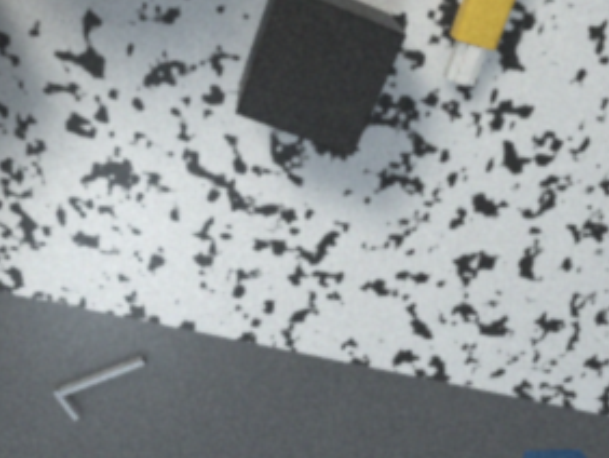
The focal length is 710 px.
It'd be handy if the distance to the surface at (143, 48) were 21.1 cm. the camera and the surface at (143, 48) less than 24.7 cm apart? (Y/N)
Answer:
N.
